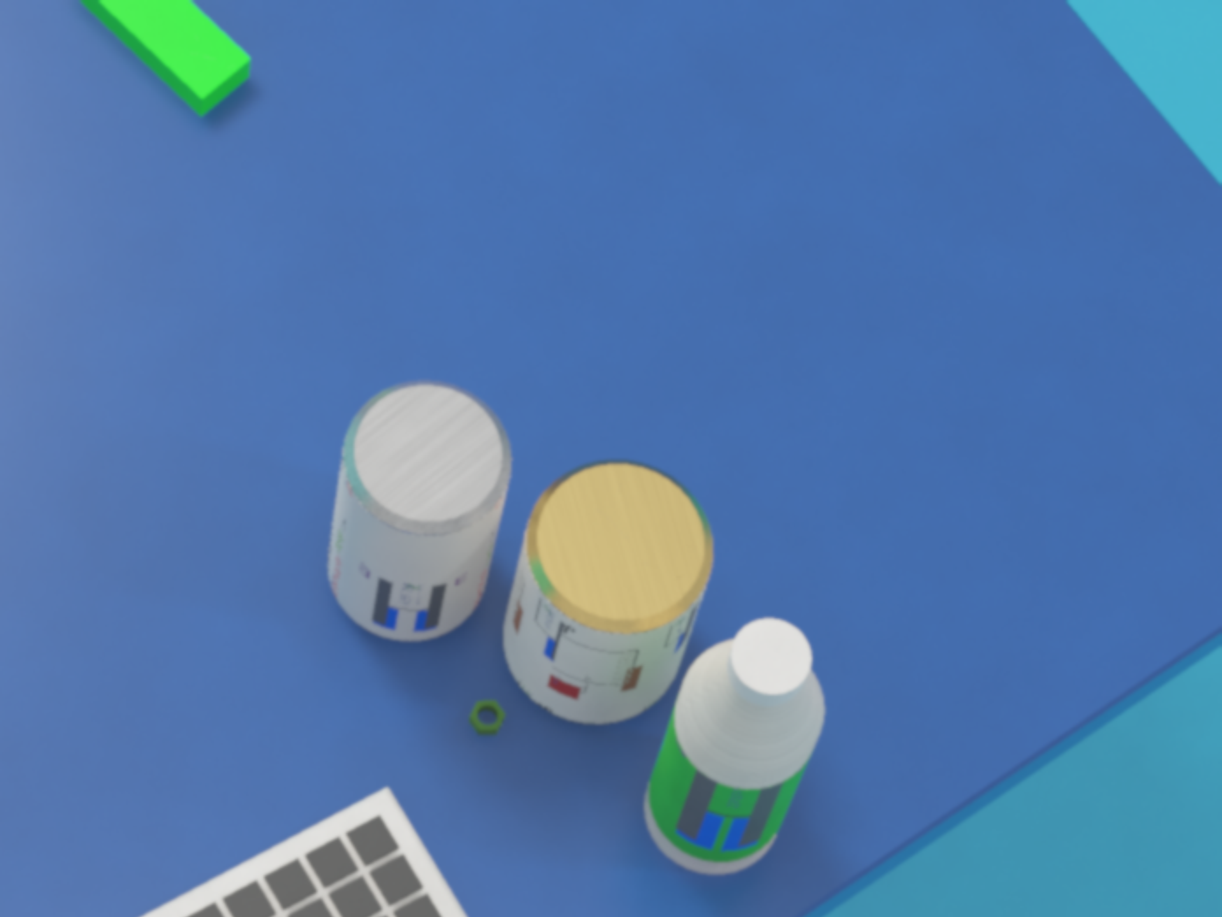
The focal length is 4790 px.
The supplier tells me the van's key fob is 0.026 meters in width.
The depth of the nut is 1.96 meters.
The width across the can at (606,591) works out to 0.07 meters.
